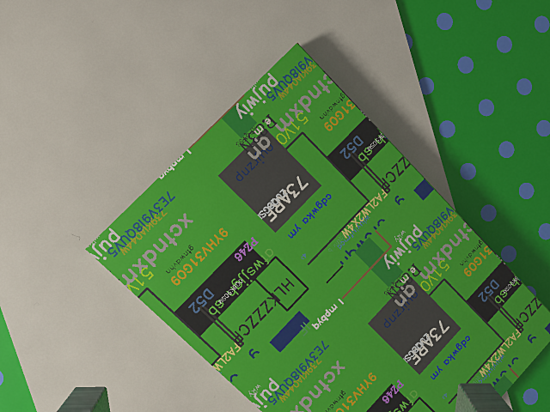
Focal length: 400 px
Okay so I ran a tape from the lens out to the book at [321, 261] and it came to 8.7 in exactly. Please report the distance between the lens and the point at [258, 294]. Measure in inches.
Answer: 8.5 in
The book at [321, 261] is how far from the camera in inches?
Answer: 8.7 in
